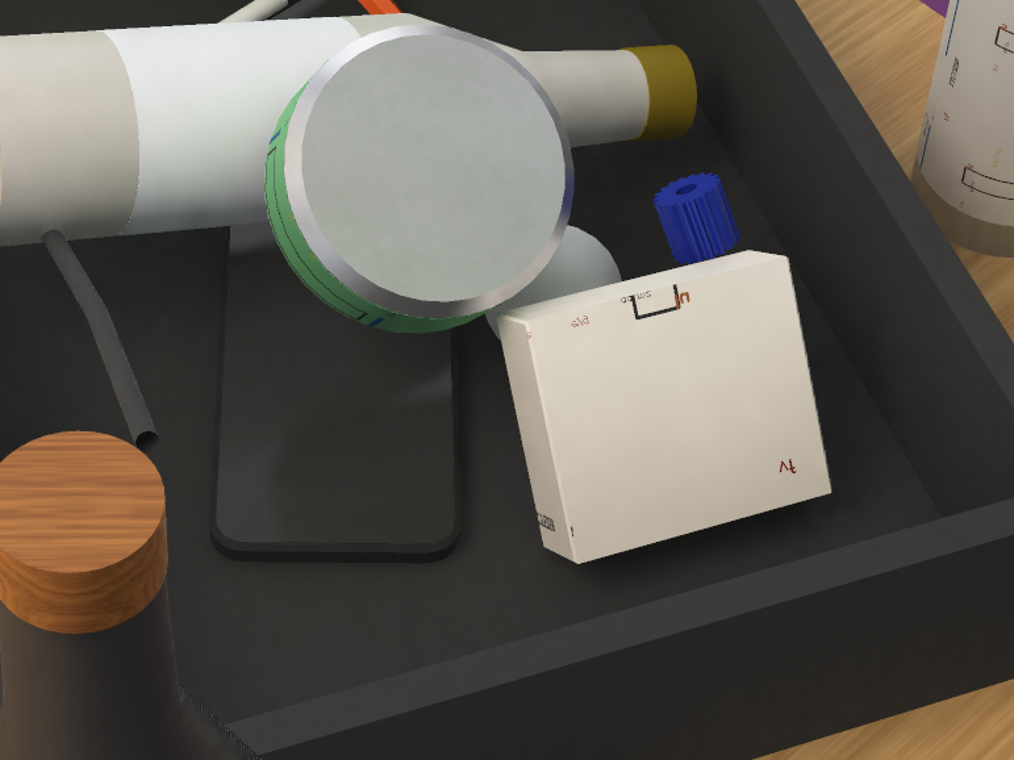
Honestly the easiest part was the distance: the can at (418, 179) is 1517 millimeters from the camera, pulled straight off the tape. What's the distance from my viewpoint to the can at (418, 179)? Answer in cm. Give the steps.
Depth: about 151.7 cm (given)
So the depth is 151.7 cm.
